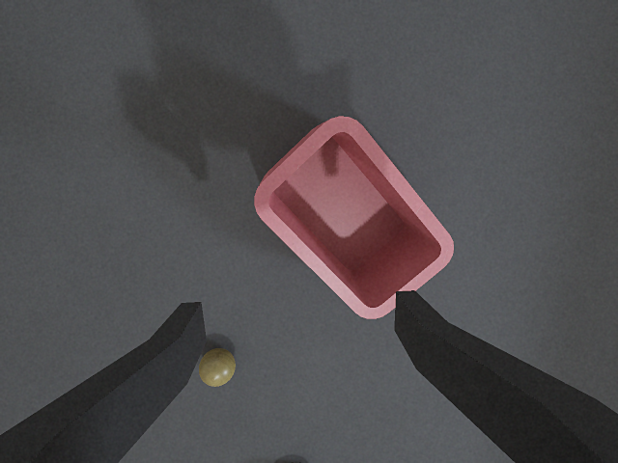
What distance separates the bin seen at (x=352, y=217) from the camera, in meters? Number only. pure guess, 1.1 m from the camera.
0.235
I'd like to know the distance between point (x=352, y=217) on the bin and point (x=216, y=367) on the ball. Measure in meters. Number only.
0.156
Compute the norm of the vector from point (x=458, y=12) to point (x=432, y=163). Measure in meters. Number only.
0.1
